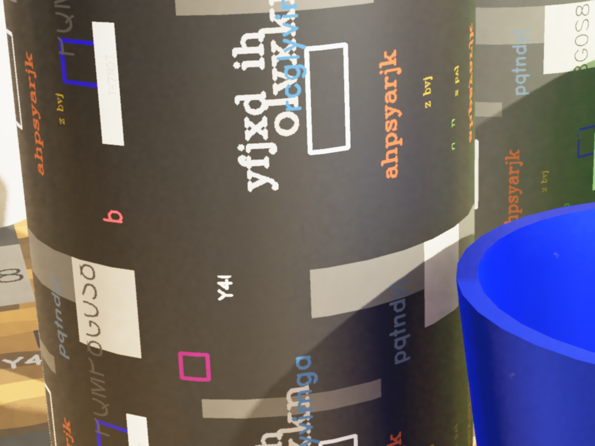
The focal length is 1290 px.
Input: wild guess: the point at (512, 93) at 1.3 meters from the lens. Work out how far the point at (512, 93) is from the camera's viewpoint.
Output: about 0.397 meters
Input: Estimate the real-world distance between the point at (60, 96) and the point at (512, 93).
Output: about 0.233 meters
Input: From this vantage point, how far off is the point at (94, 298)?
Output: about 0.196 meters
